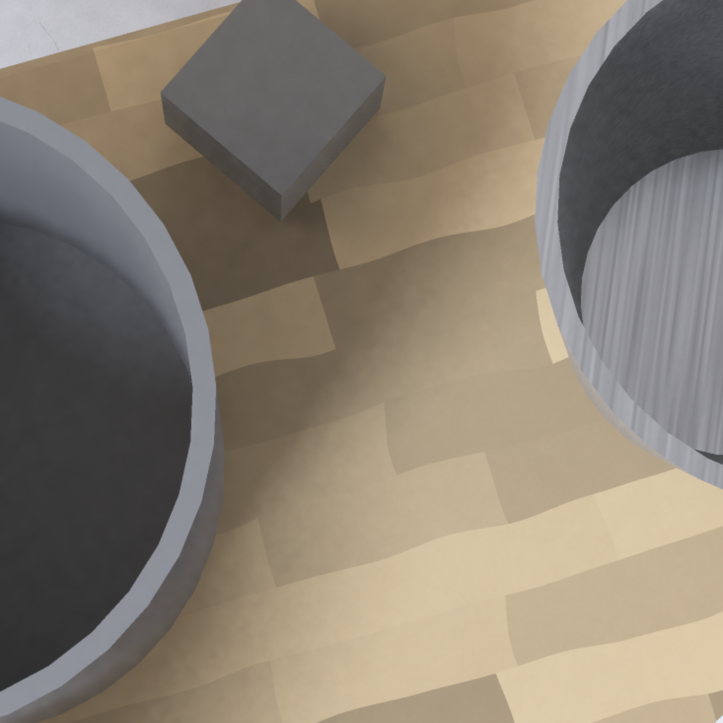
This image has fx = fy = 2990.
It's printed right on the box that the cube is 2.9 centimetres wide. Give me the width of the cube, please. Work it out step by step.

Actual span ≈ 2.9 cm (given)
No estimate is needed, so the answer is 2.9 cm.
